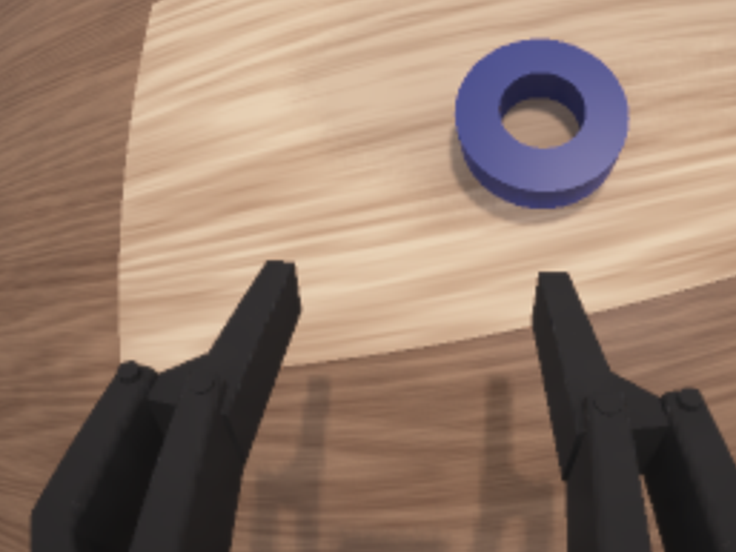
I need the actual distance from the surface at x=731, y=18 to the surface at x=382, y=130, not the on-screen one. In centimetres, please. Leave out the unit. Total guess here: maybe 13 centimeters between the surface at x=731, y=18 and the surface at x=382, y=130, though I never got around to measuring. 17.3
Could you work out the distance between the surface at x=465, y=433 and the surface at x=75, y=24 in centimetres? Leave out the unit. 34.7
